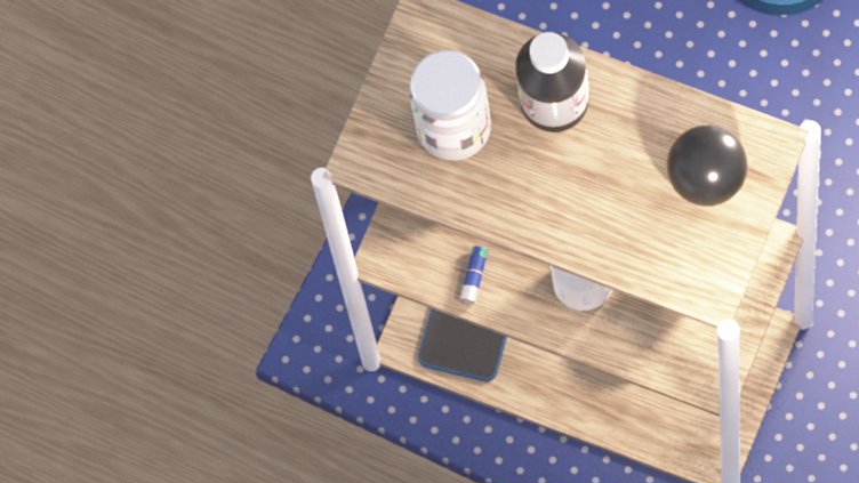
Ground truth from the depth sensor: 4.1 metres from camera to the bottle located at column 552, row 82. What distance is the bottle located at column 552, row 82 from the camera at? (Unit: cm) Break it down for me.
Depth = 410.0 cm (given)
There's nothing to calculate: the depth is 410.0 cm.
